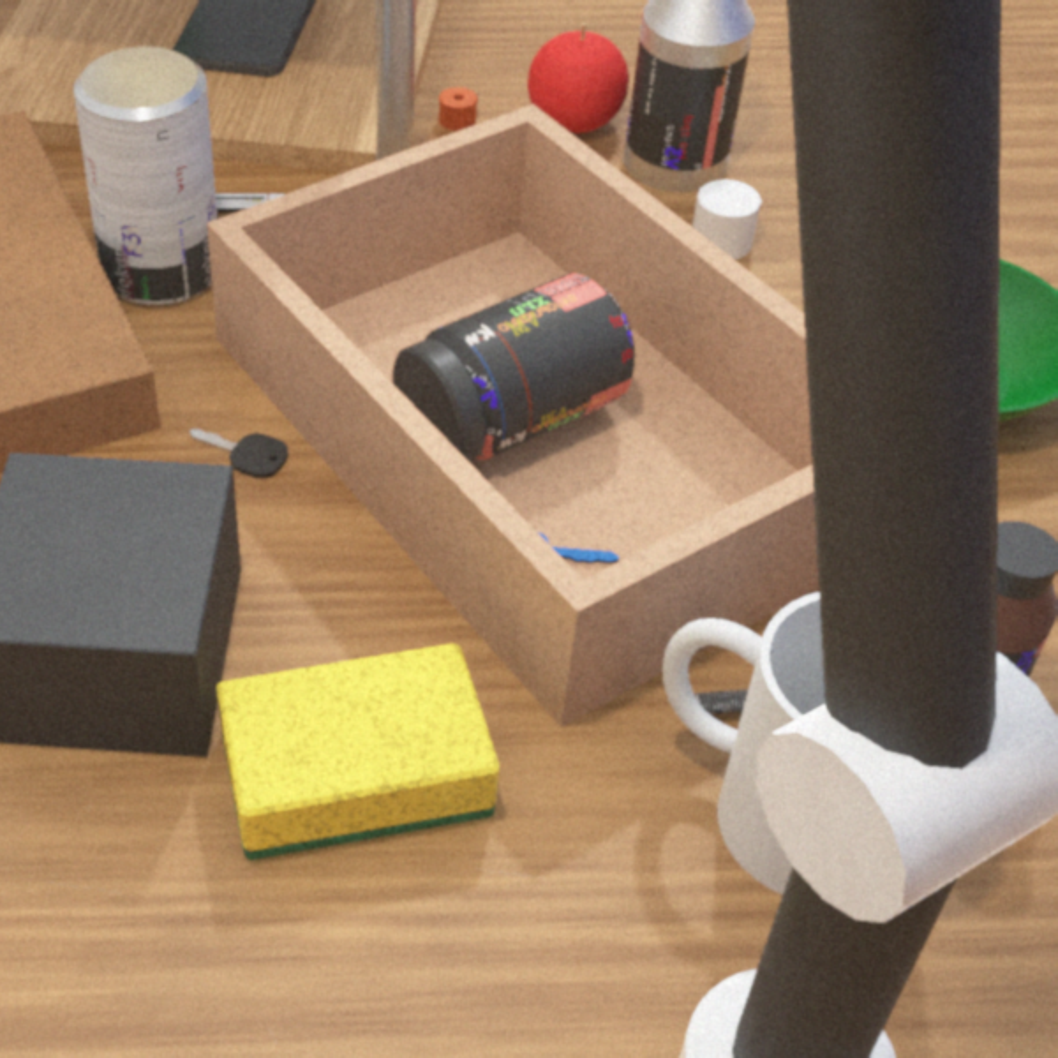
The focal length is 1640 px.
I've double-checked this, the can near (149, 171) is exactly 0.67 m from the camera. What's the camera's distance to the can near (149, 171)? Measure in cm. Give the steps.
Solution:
Depth ≈ 67.0 cm, as given
Answer: 67.0 cm
